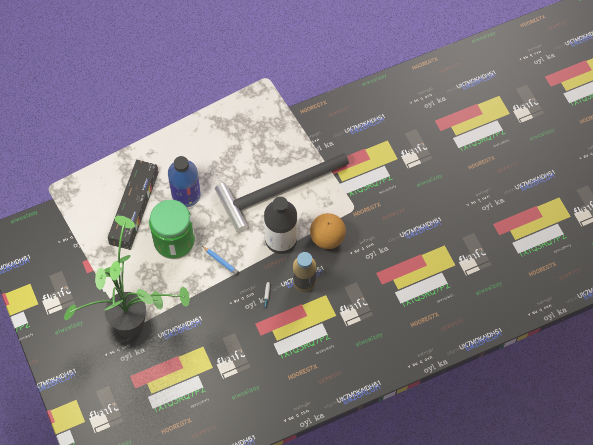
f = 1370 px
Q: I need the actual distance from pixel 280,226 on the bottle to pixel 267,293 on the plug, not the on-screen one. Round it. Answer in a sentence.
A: My estimate is 16 centimeters.
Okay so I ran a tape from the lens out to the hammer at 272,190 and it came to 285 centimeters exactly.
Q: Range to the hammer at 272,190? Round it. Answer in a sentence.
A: The depth is 285 centimeters.
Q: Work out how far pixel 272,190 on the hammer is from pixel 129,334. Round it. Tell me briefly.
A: Straight line: 43 centimeters.
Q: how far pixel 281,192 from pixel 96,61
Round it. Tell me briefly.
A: Straight line: 108 centimeters.
